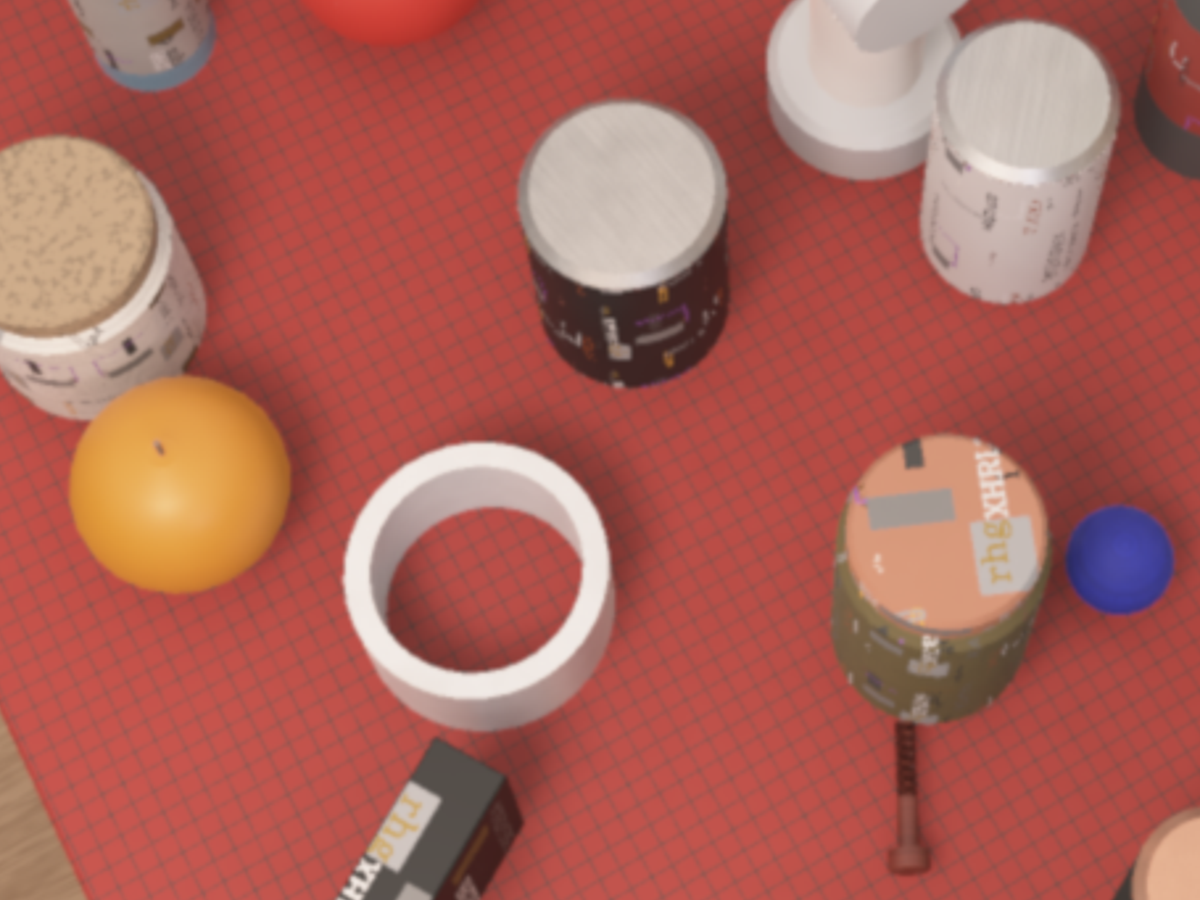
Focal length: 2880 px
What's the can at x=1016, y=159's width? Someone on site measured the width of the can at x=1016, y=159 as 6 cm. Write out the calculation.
Actual span = 6.0 cm, as given
There's nothing to calculate: the width is 6.0 cm.
